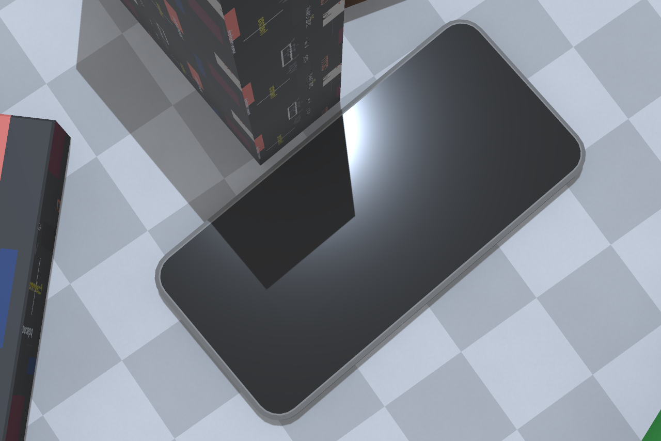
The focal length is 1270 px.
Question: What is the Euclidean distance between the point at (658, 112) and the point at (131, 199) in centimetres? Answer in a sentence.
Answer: Measured in 3D, the distance from the point at (658, 112) to the point at (131, 199) is 18.3 cm.

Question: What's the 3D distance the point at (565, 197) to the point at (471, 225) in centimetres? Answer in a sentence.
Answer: The distance from the point at (565, 197) to the point at (471, 225) is 3.6 cm.

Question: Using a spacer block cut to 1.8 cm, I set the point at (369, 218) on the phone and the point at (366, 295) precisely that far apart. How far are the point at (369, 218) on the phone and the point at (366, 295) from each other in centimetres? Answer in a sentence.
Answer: The segment joining the point at (369, 218) on the phone and the point at (366, 295) has a length of 1.8 cm.

